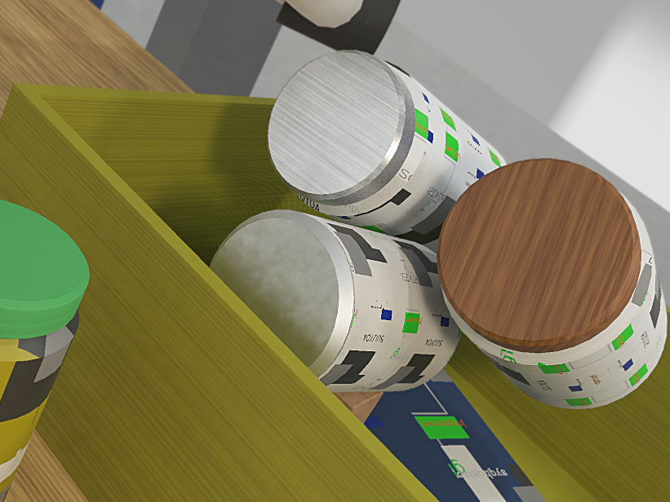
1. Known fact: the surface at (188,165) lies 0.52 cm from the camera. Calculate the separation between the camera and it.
I think there's been a mix-up: it looks like 0.516 m, not 0.52 cm.
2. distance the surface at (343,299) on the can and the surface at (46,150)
around 0.139 m
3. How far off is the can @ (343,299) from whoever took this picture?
around 0.373 m
